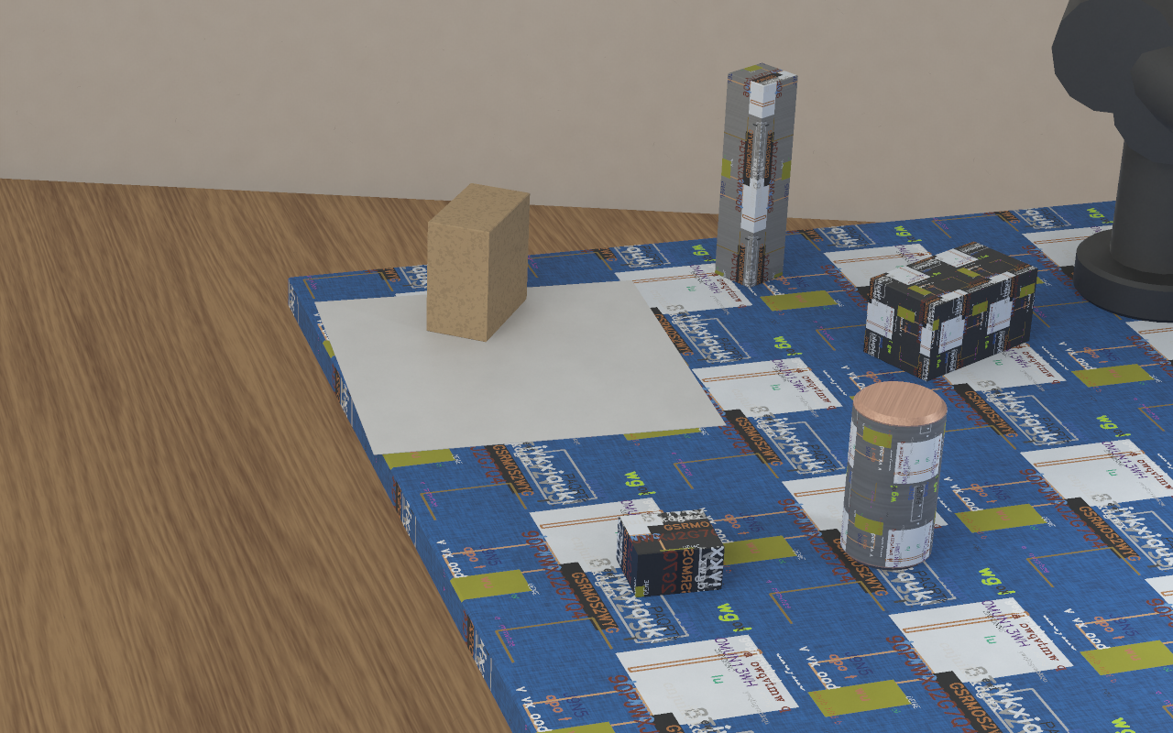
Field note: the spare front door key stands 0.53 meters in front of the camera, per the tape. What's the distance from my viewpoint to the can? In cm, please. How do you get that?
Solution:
Physical size ≈ 13.4 cm
Opposite edges: (882, 569), (902, 382)
Size in pixels = √((902 - 882)² + (569 - 382)²) = 188 px
Focal length ≈ 2660 px
Depth = focal length · physical size / size in pixels = 2660 · 13.4 / 188 = 189.6 cm
